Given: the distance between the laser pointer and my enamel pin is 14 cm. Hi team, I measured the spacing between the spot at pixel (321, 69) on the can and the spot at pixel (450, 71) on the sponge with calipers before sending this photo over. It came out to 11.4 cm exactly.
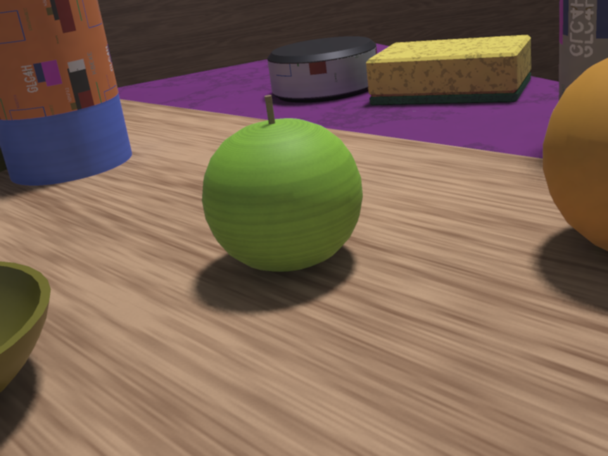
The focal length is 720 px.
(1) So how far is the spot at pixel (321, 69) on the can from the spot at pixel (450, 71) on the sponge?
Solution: 11.4 cm
